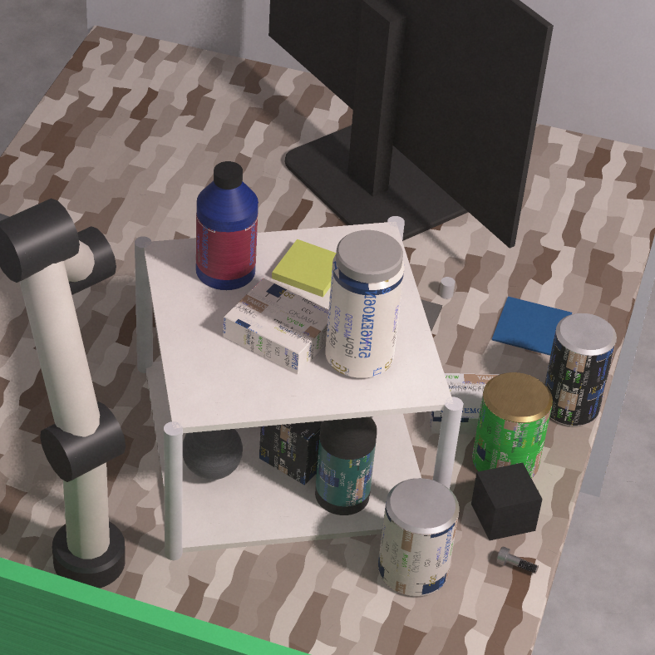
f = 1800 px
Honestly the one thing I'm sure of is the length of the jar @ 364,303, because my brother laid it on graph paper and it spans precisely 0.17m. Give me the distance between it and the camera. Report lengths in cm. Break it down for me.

Physical size = 17.0 cm (as stated)
Endpoints: (355, 376), (372, 230)
Size in the image = sqrt((372 - 355)^2 + (376 - 230)^2) = 147 px
Depth = focal length * physical size / size in the image = 1800 * 17.0 / 147 = 208.2 cm
